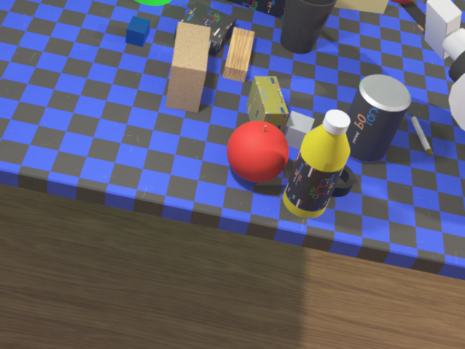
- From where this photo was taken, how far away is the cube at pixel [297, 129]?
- 102.4 cm
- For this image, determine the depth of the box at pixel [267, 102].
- 100.9 cm
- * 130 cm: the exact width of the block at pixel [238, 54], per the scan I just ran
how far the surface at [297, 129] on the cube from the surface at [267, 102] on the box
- 5.8 cm
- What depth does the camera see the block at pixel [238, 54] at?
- 113 cm
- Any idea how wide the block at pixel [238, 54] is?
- It looks closer to 3.4 cm, so I'd double-check that 130 cm.
